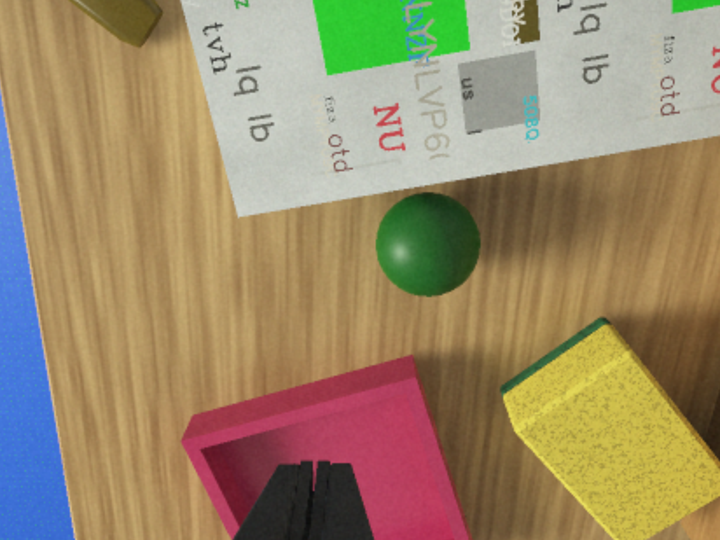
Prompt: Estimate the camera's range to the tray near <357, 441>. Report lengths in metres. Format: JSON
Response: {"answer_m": 0.295}

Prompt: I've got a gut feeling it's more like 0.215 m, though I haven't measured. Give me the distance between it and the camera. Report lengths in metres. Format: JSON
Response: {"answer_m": 0.295}

